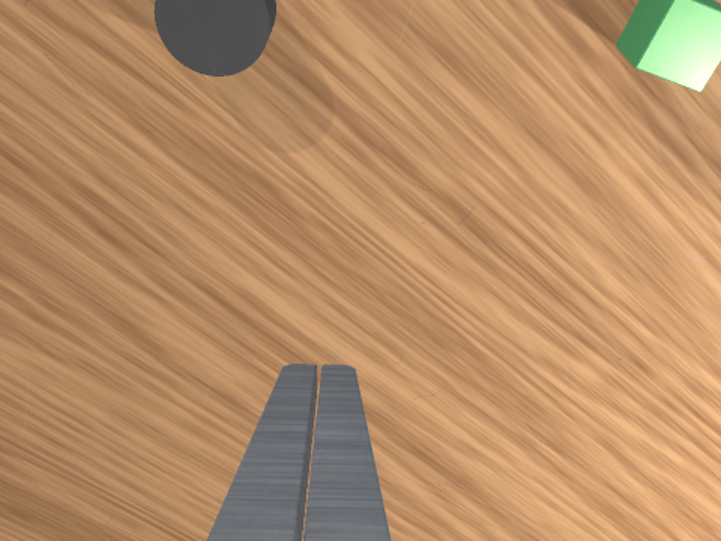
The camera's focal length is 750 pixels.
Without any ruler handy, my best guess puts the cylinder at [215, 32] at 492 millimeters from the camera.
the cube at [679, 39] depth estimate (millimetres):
249
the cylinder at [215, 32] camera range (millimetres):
256
